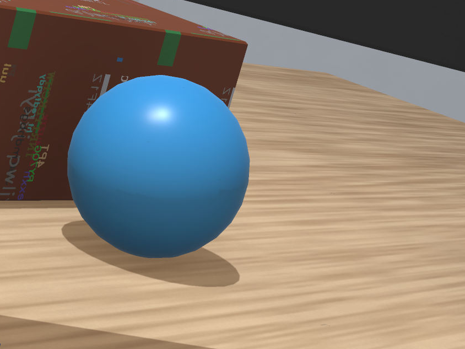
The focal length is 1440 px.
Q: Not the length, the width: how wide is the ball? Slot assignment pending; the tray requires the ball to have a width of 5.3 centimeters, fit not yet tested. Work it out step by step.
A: Distance ≈ 43.6 cm
Edge pixels: (67, 166), (249, 166)
Size in pixels = 249 - 67 = 182 px
True size = distance · size in pixels / focal length = 43.6 · 182 / 1440 = 5.5 cm
